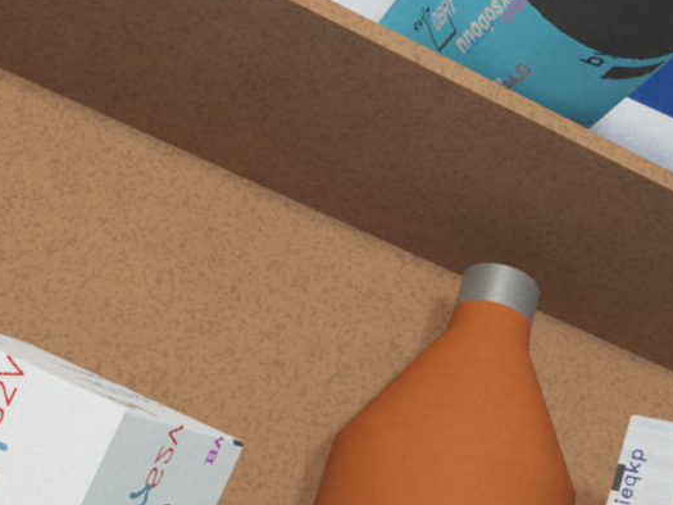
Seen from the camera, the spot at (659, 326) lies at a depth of 57.4 centimetres.
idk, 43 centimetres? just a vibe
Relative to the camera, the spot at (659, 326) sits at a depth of 57.4 centimetres.
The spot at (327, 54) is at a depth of 47.8 centimetres.
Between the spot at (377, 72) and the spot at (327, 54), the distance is 1.8 centimetres.
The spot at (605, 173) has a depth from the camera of 49.1 centimetres.
